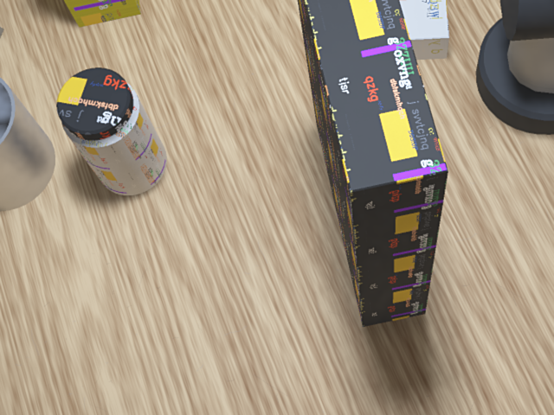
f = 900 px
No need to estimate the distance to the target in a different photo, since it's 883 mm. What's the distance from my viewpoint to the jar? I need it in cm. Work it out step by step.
Actual size ~ 6.2 cm
Edges: (81, 152), (145, 109)
Apparent size = sqrt((145 - 81)**2 + (152 - 109)**2) = 77 px
Depth = focal length * actual size / apparent size = 900 * 6.2 / 77 = 72.5 cm
